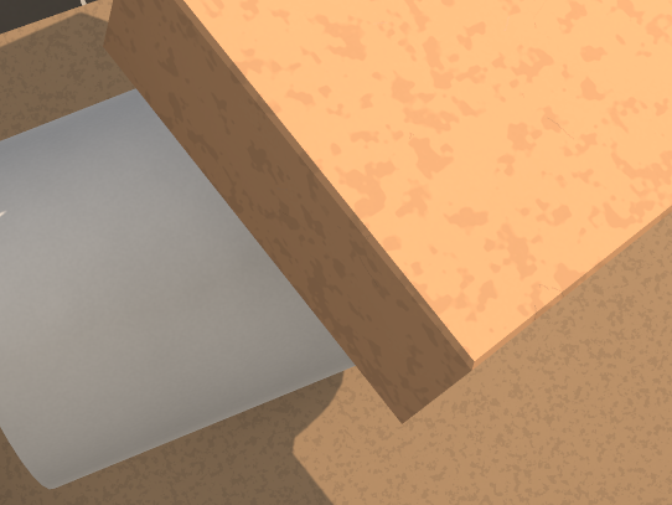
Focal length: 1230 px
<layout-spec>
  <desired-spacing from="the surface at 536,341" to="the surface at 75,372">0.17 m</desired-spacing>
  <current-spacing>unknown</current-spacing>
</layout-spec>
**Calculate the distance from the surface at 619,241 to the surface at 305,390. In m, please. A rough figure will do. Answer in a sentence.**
The distance is about 0.15 m.

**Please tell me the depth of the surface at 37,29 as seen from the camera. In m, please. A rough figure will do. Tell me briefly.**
Estimated at 0.34 m.

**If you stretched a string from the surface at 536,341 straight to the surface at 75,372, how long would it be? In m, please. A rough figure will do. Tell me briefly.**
Roughly 0.14 m.

